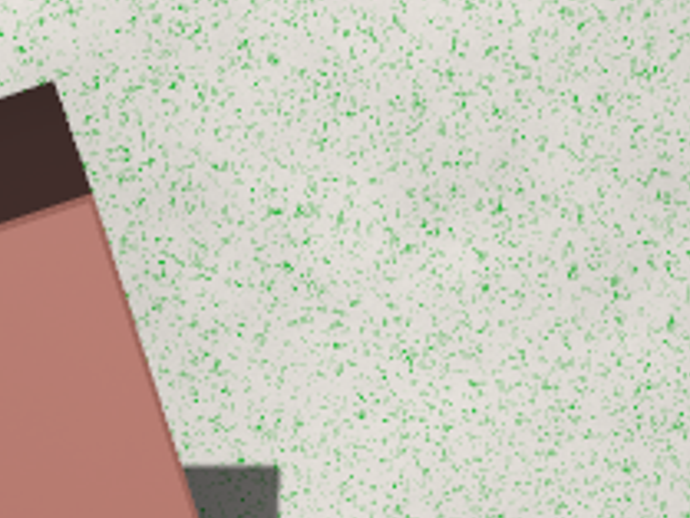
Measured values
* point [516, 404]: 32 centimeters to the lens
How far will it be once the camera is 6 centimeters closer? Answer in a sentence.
That comes to 26 centimeters.
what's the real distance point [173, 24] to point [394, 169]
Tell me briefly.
5.1 centimeters
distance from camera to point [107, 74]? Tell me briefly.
28.4 centimeters from the camera.
